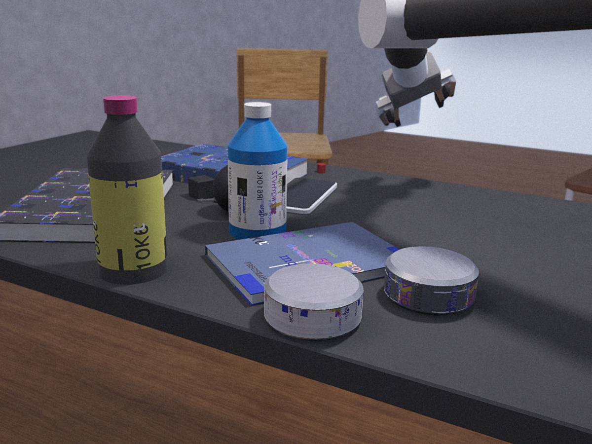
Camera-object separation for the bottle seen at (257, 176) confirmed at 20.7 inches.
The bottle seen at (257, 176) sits 20.7 inches from the camera.
